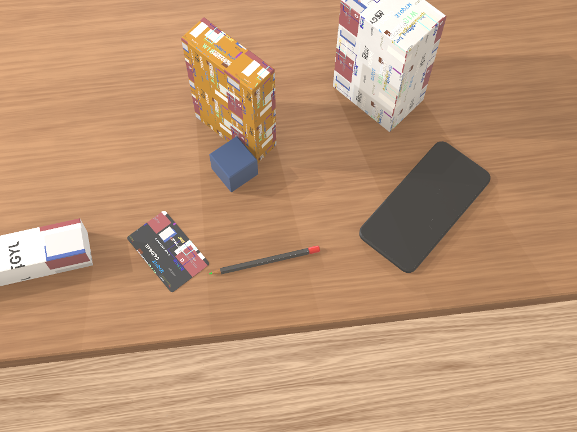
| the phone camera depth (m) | 0.987 |
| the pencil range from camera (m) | 0.961 |
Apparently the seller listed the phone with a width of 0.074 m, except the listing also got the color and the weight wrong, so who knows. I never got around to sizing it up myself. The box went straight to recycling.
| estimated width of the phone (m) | 0.077 |
